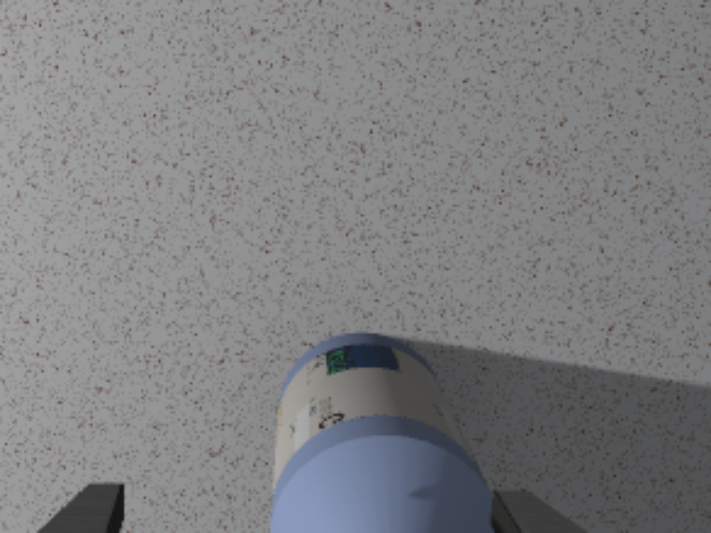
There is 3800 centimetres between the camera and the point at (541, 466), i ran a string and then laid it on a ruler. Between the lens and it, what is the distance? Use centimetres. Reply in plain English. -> 3800 centimetres can't be right. It looks like about 33.9 centimetres.
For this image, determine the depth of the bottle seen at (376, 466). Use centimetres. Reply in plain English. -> Depth: 22.1 centimetres.
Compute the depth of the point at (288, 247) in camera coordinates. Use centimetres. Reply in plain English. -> 31.2 centimetres or so.
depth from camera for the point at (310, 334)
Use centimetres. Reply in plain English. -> About 32 centimetres.
